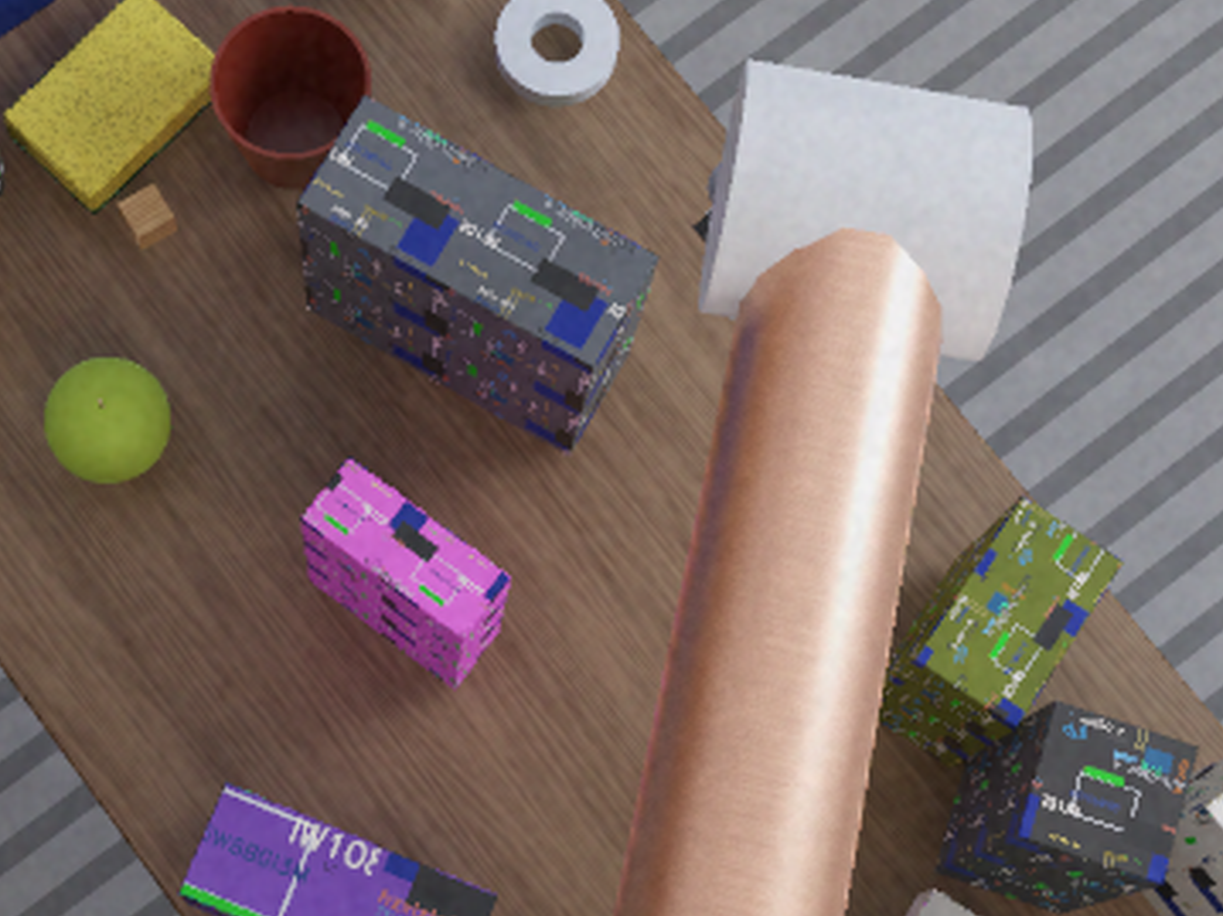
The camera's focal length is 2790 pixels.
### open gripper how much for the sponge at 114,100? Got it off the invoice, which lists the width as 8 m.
It looks closer to 8 cm, so I'd double-check that 8 m.

